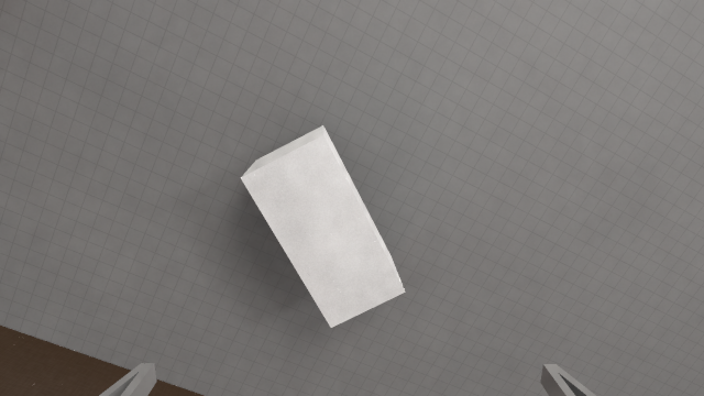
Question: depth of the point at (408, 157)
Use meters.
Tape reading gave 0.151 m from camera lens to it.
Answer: 0.151 m.

